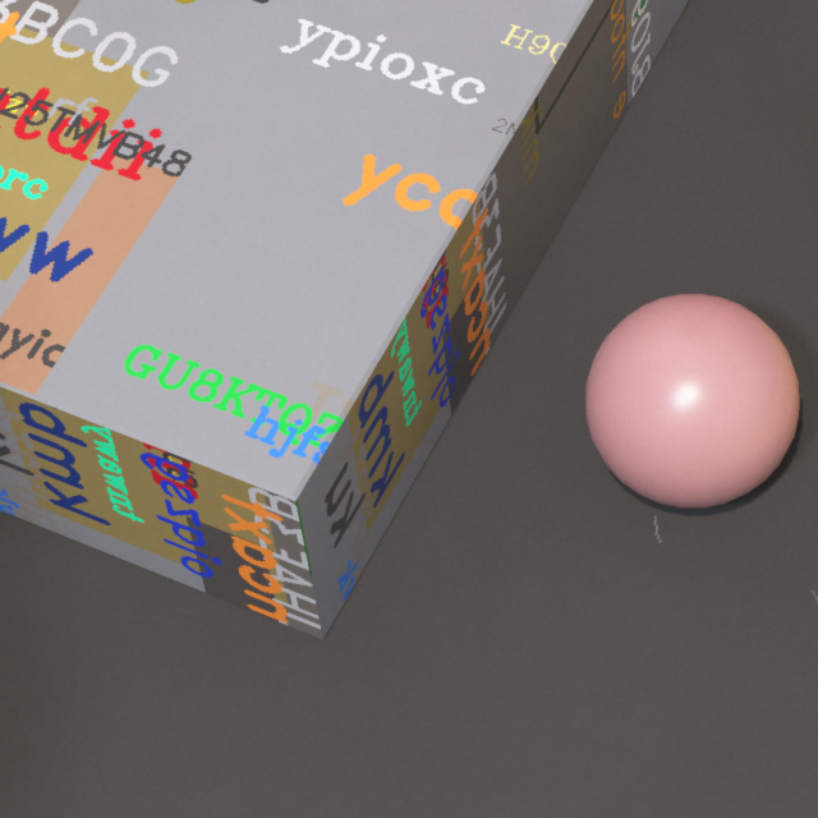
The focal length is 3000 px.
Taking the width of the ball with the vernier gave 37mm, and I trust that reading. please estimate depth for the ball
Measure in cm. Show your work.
True size ≈ 3.7 cm (from the question)
Opposite edges: (617, 476), (767, 326)
Size in the image = √((767 - 617)² + (476 - 326)²) = 212 px
Distance from the camera = focal length × true size / size in the image = 3000 × 3.7 / 212 = 52.4 cm
